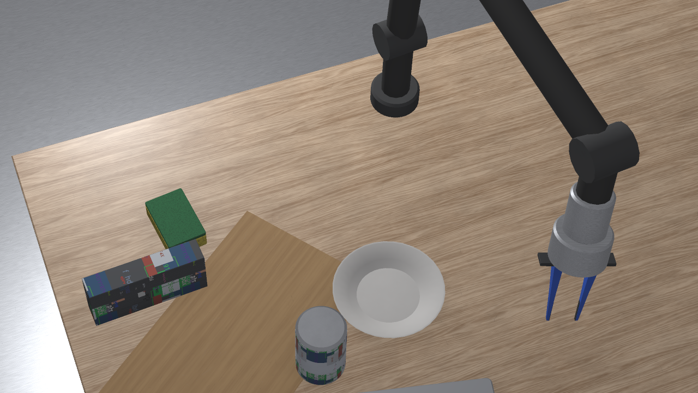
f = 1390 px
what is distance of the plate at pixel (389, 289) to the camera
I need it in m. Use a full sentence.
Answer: In camera coordinates, the plate at pixel (389, 289) has a depth of 2.13 meters.
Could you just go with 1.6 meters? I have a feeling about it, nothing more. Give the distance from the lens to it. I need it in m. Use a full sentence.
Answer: Relative to the camera, the plate at pixel (389, 289) sits at a depth of 2.13 meters.
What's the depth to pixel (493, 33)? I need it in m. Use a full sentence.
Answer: Pixel (493, 33) has a depth from the camera of 2.44 meters.
